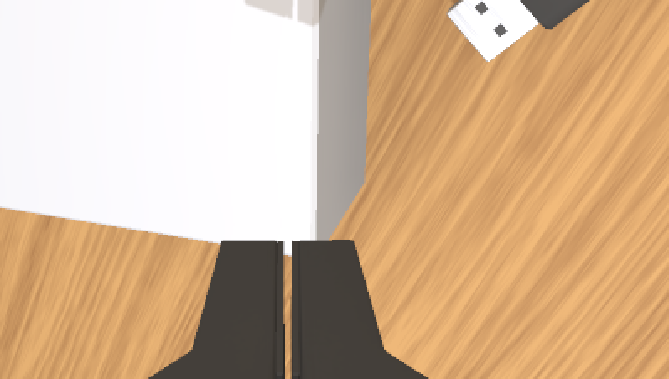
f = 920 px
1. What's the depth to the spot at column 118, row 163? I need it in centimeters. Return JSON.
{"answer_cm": 16.8}
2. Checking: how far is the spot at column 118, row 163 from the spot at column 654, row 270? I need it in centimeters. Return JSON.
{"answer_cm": 10.6}
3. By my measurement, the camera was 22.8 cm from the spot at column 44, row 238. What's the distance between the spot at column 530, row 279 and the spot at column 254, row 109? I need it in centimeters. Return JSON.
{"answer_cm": 7.4}
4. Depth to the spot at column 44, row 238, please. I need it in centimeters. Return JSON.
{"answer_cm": 22.8}
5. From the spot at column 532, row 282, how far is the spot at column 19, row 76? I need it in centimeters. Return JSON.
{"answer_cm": 11}
